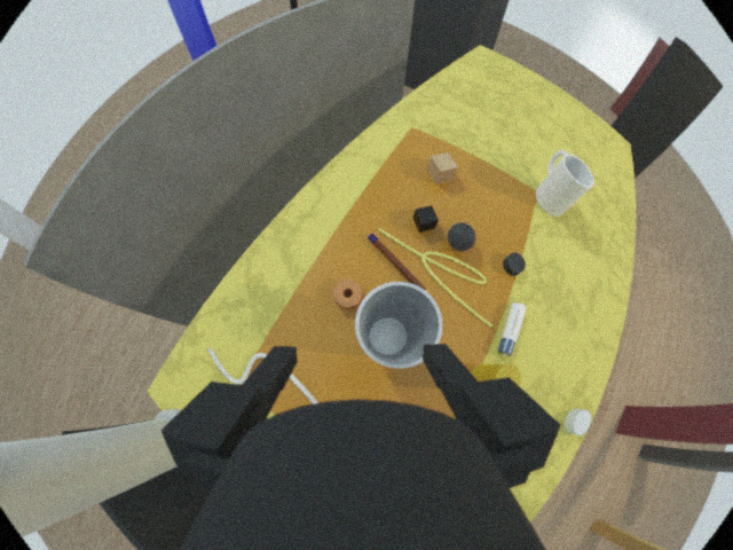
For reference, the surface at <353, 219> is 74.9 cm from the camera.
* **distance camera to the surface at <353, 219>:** 74.9 cm
